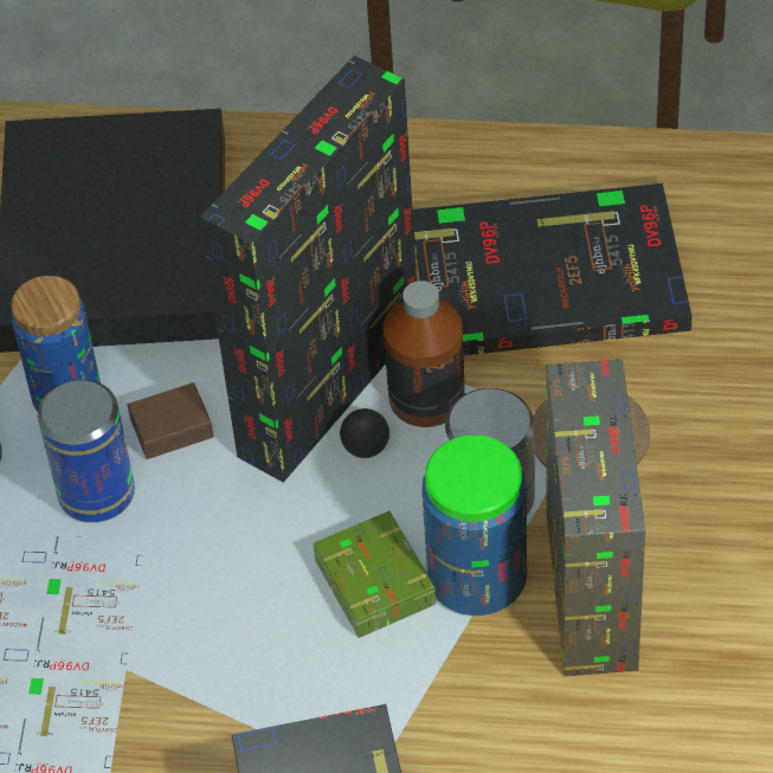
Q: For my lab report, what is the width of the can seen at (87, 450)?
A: In reality, the can seen at (87, 450) is 0.06 m wide.
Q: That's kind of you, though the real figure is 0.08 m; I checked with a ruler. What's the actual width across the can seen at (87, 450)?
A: The true width of the can seen at (87, 450) is 0.08 m.
